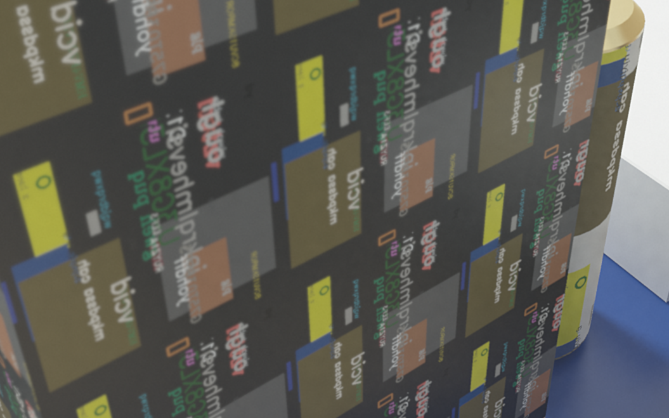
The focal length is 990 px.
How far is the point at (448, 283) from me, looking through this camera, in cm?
25.5 cm
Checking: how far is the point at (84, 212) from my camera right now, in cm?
17.2 cm
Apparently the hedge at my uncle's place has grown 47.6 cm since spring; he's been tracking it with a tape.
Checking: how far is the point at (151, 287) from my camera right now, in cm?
19 cm
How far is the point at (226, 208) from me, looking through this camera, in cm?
19.3 cm
